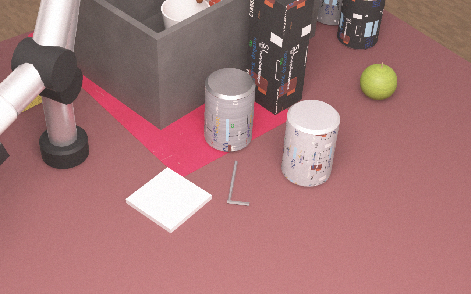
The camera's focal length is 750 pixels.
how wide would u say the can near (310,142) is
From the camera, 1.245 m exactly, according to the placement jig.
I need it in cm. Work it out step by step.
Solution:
Distance = 124.5 cm, as given
Edge pixels: (284, 138), (335, 147)
Size in the image = √((335 − 284)² + (147 − 138)²) = 52 px
Physical size = distance × size in the image / focal length = 124.5 × 52 / 750 = 8.6 cm
